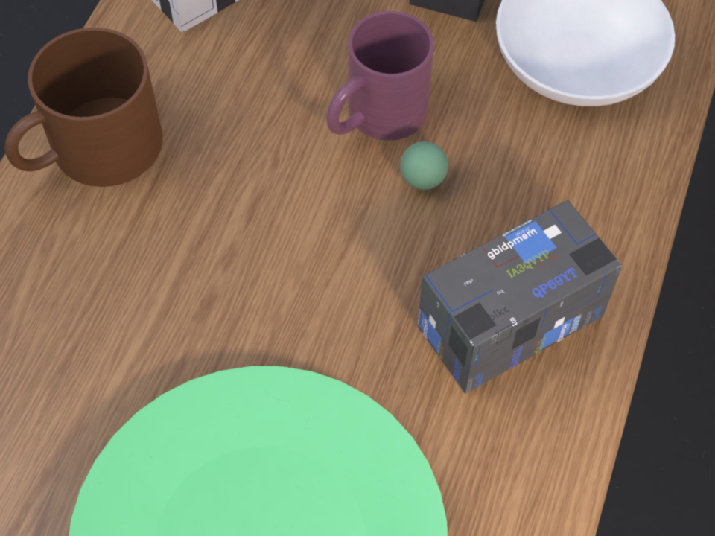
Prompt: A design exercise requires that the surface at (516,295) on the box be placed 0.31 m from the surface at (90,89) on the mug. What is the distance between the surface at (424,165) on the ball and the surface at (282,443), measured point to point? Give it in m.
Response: About 0.247 m.

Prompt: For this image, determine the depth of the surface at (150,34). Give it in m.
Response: About 1.07 m.

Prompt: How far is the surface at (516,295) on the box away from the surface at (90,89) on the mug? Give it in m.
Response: About 0.408 m.

